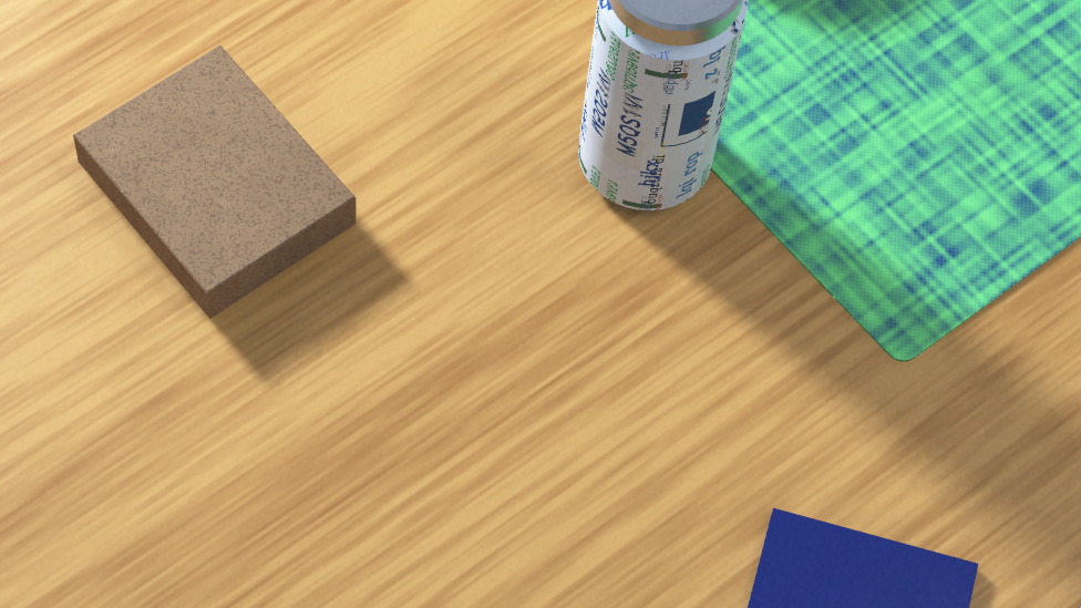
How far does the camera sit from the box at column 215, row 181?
118.2 cm

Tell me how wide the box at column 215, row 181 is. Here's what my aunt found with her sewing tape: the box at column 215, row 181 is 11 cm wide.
11 cm

